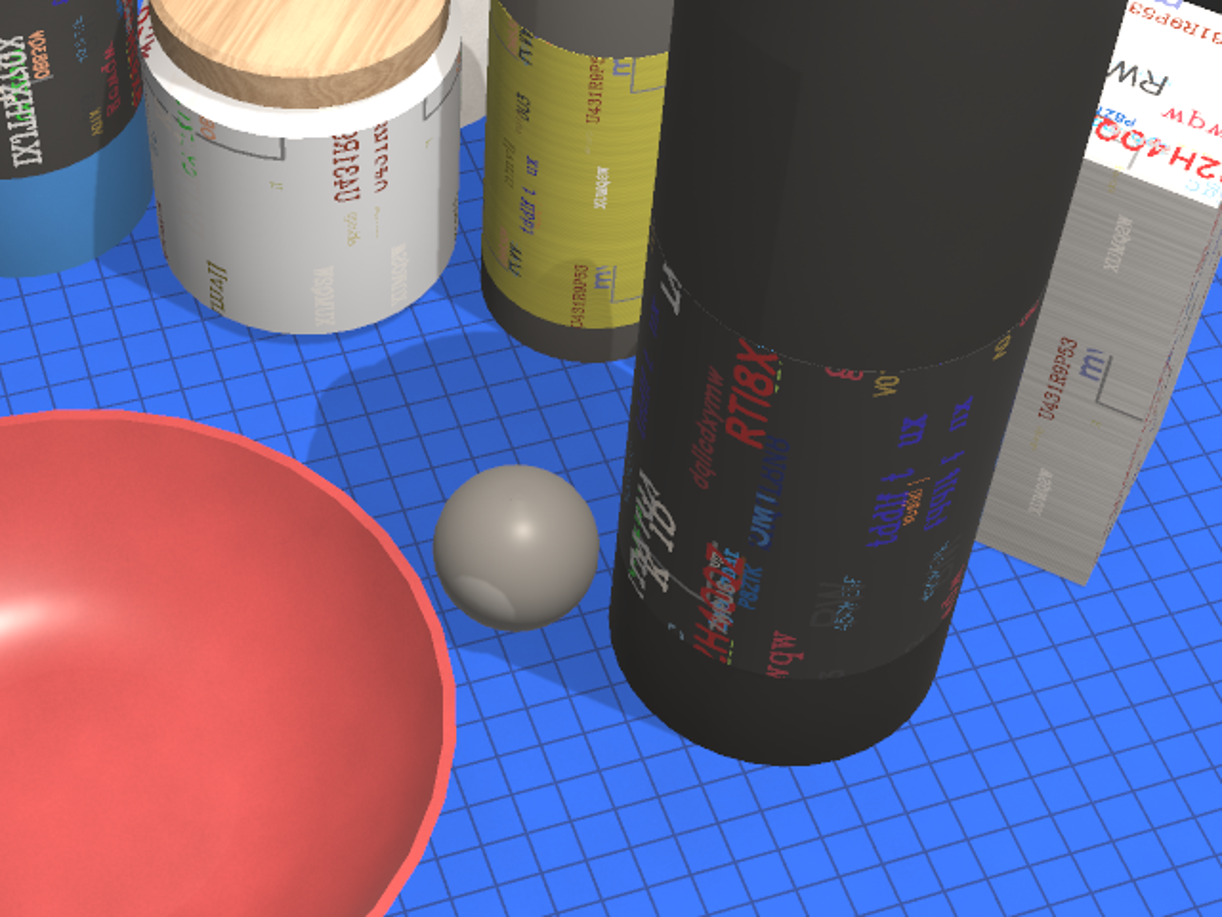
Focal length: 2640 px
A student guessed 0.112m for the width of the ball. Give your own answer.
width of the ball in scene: 0.042m
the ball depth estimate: 0.657m
